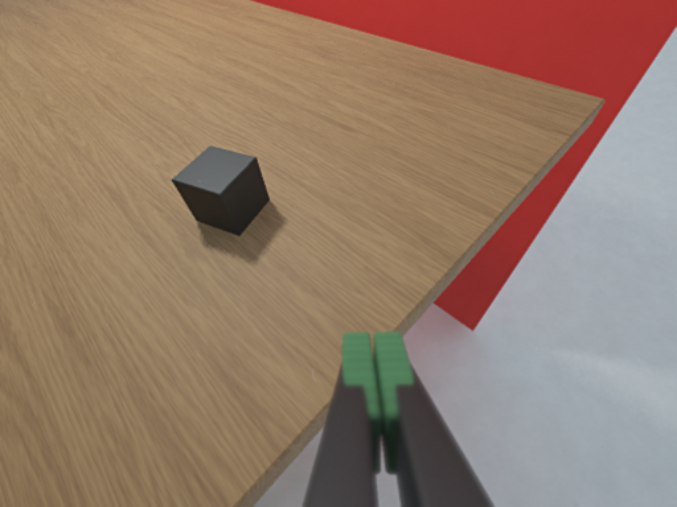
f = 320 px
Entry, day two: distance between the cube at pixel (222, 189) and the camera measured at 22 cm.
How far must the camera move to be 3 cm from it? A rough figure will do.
19 cm
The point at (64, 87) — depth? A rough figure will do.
44 cm
